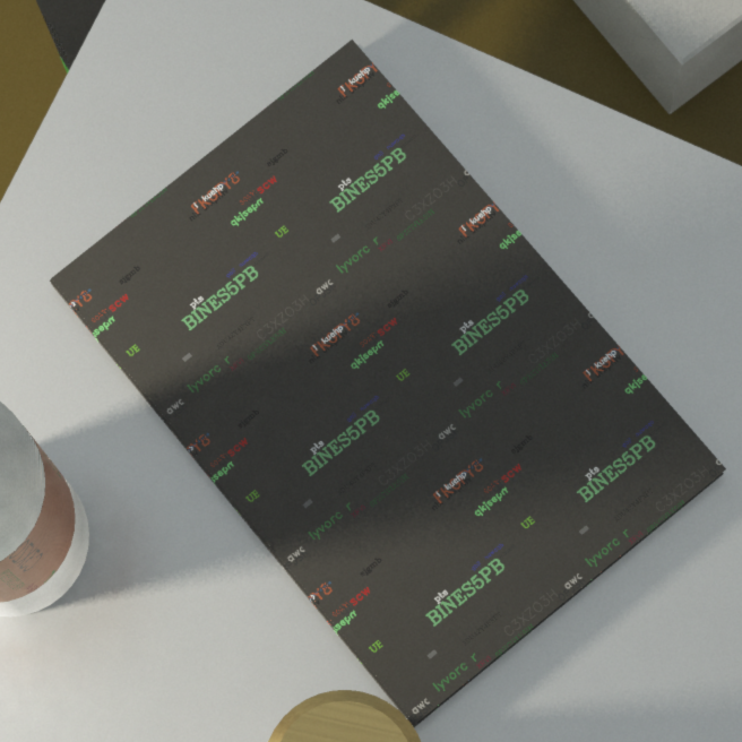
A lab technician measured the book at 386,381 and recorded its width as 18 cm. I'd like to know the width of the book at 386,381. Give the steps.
Real size ≈ 18.0 cm, as given
Answer: 18.0 cm
